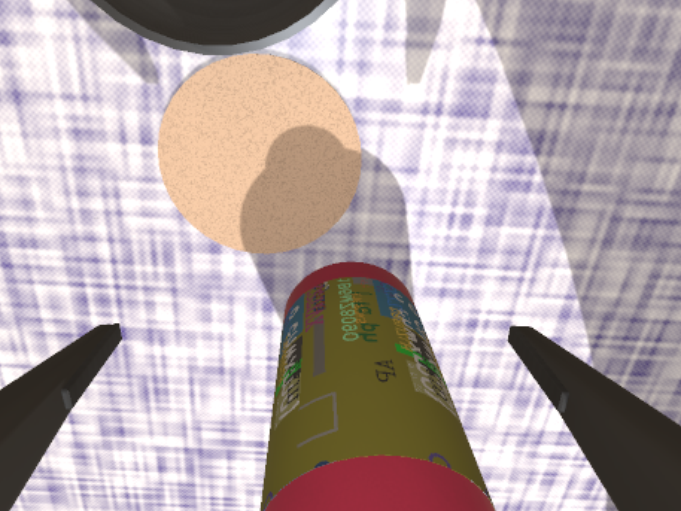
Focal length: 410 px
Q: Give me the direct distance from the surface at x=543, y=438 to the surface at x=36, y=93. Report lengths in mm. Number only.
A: 324
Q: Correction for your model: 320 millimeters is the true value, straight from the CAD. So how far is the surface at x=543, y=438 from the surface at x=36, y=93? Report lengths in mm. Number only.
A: 320
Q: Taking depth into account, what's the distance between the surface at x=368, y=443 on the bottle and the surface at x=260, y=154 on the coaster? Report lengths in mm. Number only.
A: 117
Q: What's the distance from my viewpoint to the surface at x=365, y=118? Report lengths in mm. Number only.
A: 172
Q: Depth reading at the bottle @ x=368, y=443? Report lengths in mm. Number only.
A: 114
